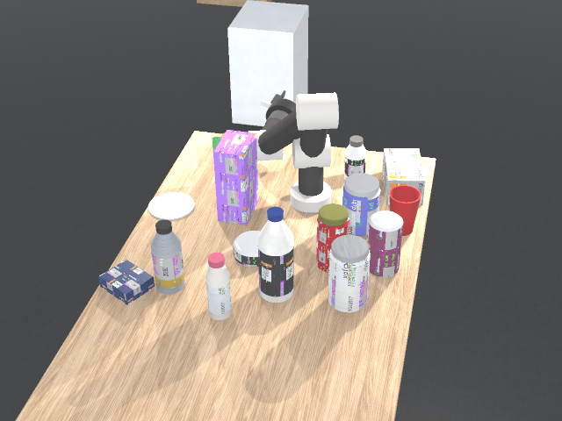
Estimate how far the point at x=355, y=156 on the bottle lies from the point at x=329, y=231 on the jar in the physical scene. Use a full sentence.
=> Going straight from the point at x=329, y=231 on the jar to the point at x=355, y=156 on the bottle covers 0.33m.
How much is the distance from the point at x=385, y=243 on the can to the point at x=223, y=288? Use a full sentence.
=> The segment joining the point at x=385, y=243 on the can and the point at x=223, y=288 has a length of 0.32m.
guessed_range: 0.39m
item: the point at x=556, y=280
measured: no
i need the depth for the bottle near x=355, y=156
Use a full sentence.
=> The depth of the bottle near x=355, y=156 is 1.89m.
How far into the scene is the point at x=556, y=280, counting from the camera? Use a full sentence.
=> Relative to the camera, the point at x=556, y=280 sits at a depth of 2.73m.
